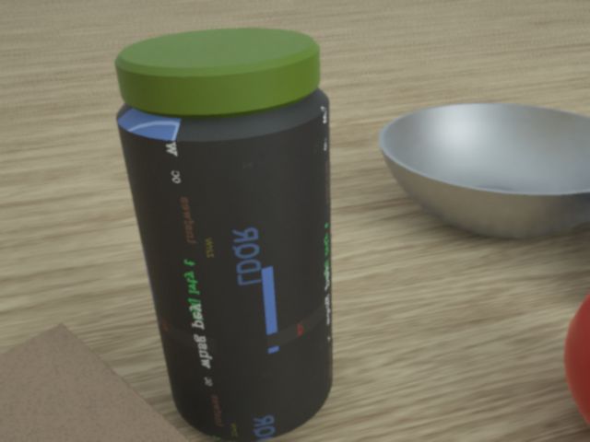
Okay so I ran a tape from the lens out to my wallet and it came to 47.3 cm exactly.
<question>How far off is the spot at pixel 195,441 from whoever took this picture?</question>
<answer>The spot at pixel 195,441 sits about 23 cm away.</answer>
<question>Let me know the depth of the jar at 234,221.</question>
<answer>Close to 17.4 cm.</answer>
